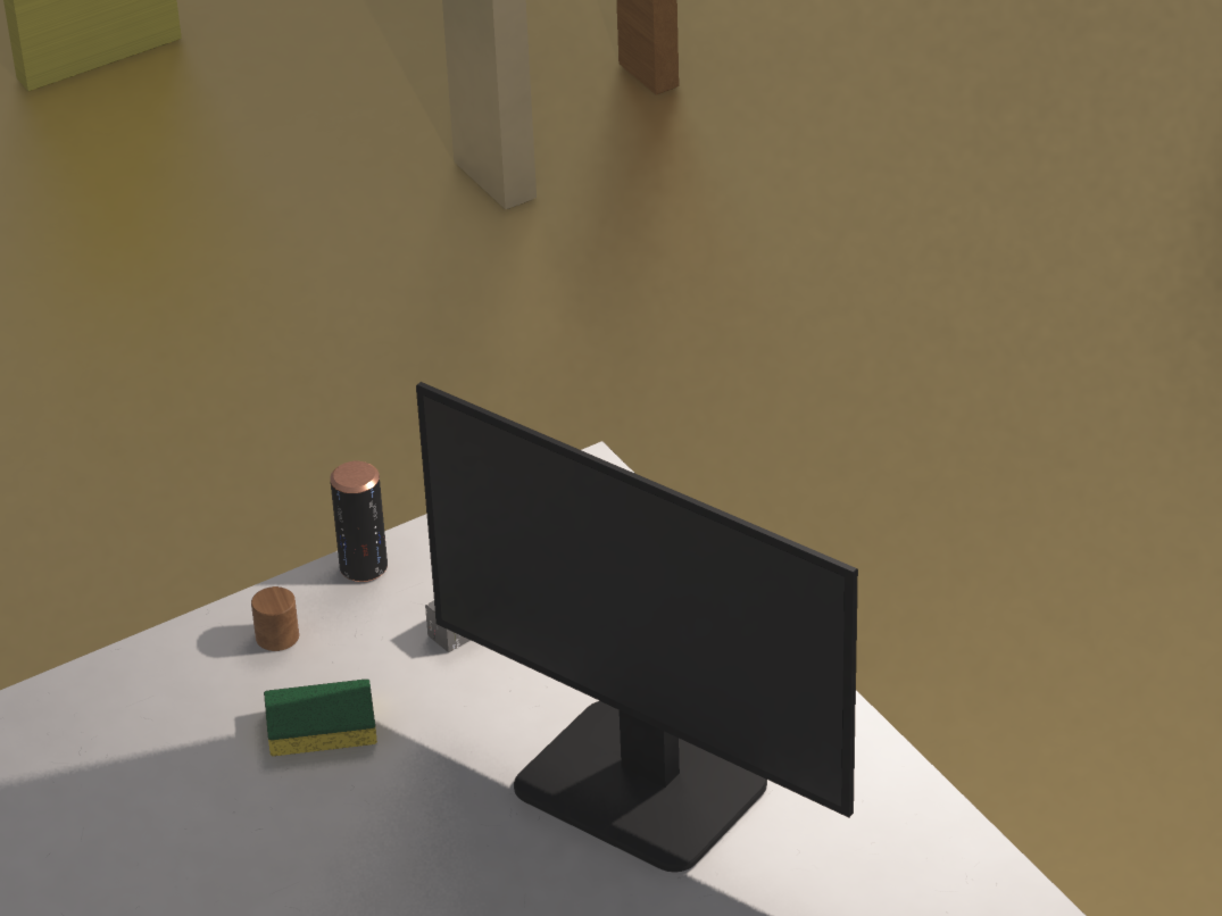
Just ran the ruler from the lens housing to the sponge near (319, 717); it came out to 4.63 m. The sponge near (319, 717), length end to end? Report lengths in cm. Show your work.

Distance ≈ 463.0 cm, as given
Edge pixels: (267, 723), (373, 711)
Size in pixels = √((373 - 267)² + (723 - 711)²) = 107 px
Focal length ≈ 3490 px
True size = distance × size in pixels / focal length = 463.0 × 107 / 3490 = 14.2 cm
